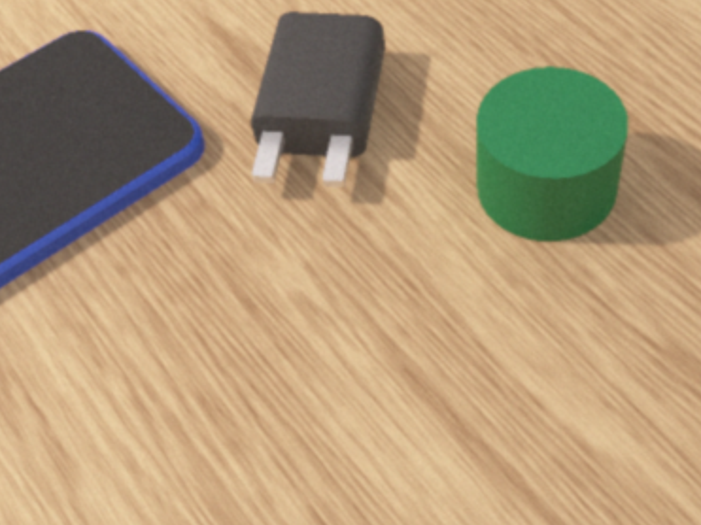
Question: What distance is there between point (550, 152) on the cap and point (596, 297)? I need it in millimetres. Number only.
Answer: 44

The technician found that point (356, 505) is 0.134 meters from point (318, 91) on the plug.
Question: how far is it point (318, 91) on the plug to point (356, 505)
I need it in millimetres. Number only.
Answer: 134

